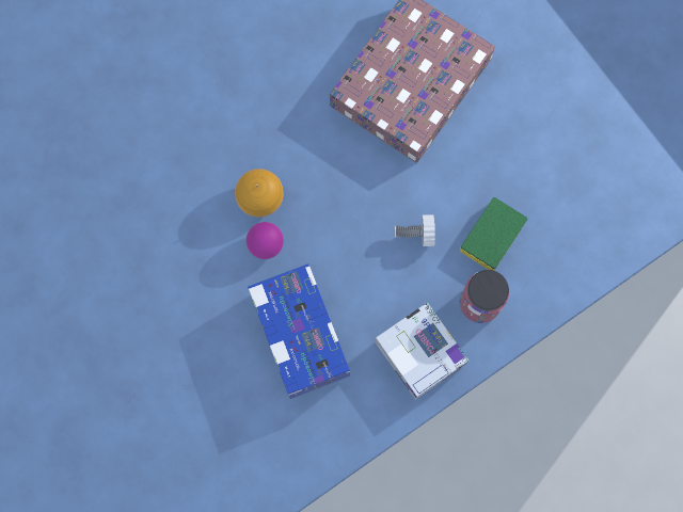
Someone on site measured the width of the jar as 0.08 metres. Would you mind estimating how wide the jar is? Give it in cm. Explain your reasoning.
True size ≈ 8.0 cm (given)
No estimate is needed, so the answer is 8.0 cm.
